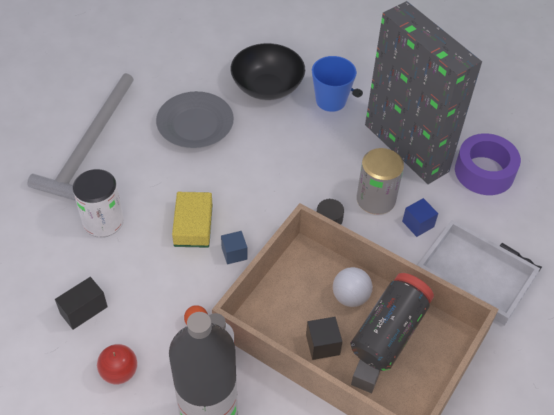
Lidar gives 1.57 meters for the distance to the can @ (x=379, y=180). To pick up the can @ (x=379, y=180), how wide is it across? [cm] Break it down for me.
Depth = 157.0 cm (given)
Endpoints: (359, 178), (399, 184)
Size in the image = sqrt((399 - 359)**2 + (184 - 178)**2) = 40 px
Focal length ~ 820 px
Actual size = depth * size in the image / focal length = 157.0 * 40 / 820 = 7.7 cm
